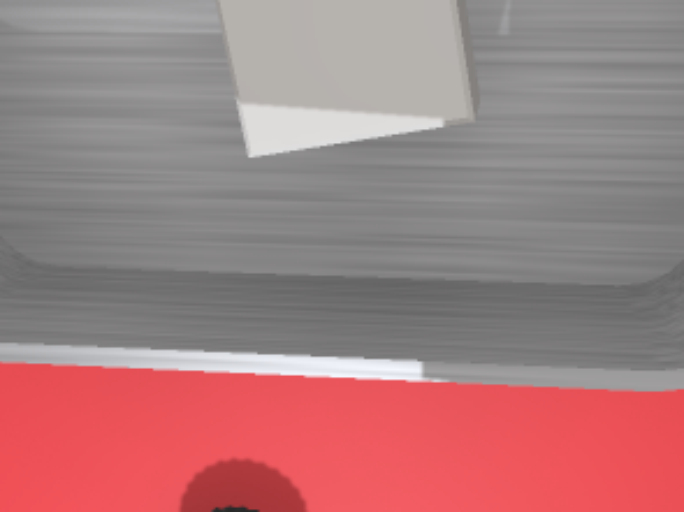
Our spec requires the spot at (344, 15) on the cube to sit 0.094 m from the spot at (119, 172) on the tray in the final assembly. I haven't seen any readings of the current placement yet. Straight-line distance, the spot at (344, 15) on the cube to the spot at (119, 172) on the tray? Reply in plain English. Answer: Straight-line distance, the spot at (344, 15) on the cube to the spot at (119, 172) on the tray: 0.068 m.
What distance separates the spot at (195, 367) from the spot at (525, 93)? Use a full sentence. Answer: The Euclidean distance from the spot at (195, 367) to the spot at (525, 93) measures 0.075 m.
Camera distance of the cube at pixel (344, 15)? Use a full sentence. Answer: The range from the camera to the cube at pixel (344, 15) is 0.131 m.
